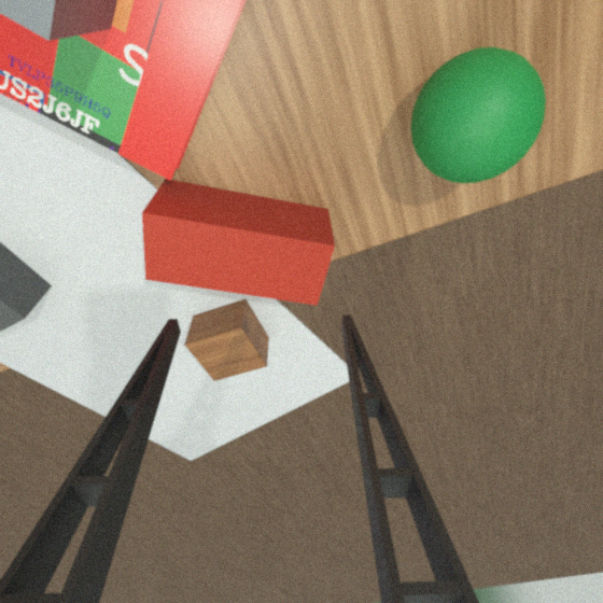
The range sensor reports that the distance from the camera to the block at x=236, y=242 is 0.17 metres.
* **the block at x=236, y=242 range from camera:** 0.17 metres.
